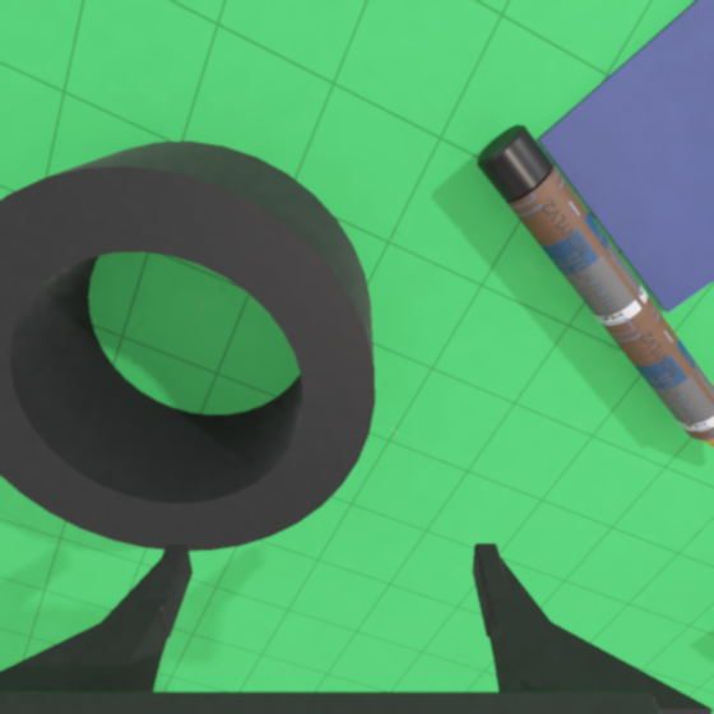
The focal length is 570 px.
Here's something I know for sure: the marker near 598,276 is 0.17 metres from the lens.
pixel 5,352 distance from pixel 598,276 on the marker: 0.17 metres
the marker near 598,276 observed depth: 0.17 metres
